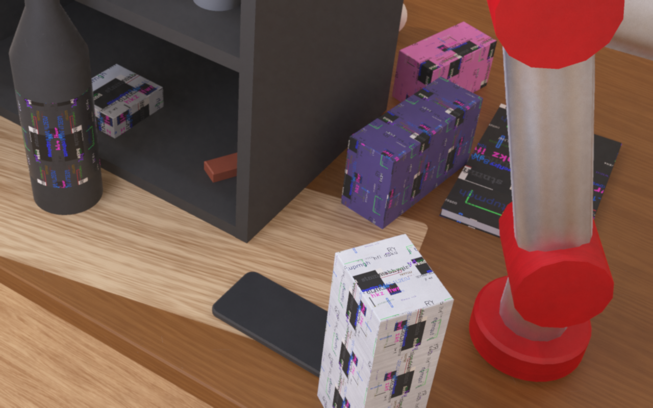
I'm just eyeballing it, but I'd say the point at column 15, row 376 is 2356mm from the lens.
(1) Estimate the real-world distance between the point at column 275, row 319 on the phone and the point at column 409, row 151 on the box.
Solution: 232mm.
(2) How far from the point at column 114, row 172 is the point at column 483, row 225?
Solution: 428mm.
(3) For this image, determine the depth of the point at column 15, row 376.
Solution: 1939mm.
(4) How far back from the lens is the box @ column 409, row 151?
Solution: 985mm.
